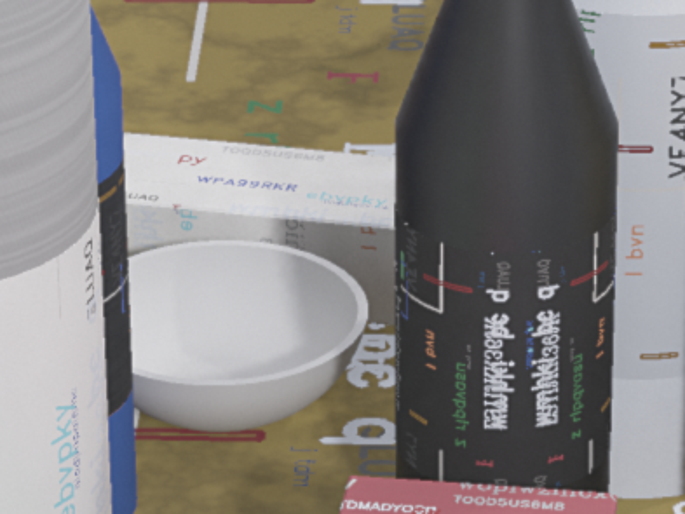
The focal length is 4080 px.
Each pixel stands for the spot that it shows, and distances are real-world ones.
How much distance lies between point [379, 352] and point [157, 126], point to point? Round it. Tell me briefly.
Around 7 inches.
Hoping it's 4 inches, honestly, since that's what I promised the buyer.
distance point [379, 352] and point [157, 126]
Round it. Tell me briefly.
Looks like 7 inches.
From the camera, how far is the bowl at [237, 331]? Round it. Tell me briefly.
50 inches from the camera.
